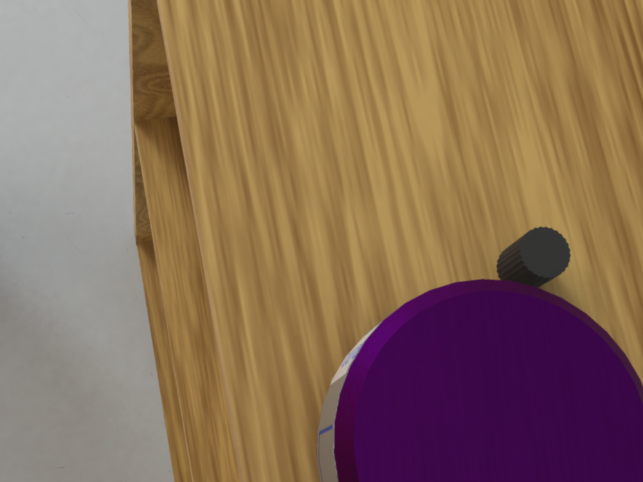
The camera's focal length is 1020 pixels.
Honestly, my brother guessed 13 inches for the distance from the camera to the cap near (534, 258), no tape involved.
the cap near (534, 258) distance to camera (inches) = 11
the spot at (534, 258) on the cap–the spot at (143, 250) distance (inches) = 22
